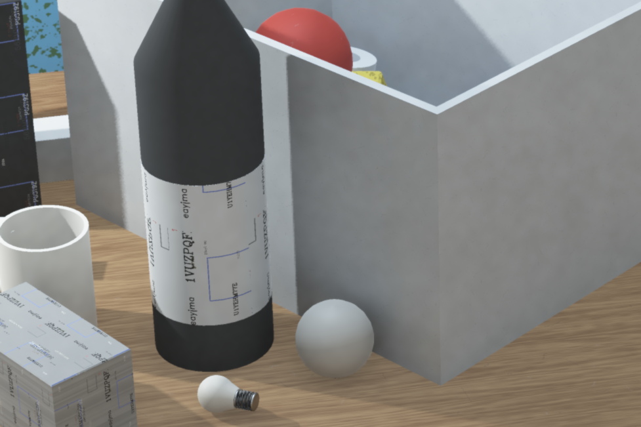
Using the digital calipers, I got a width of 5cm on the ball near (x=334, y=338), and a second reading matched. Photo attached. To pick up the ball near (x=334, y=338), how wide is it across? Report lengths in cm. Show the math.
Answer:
Physical size ≈ 5.0 cm (from the question)
So the width is 5.0 cm.
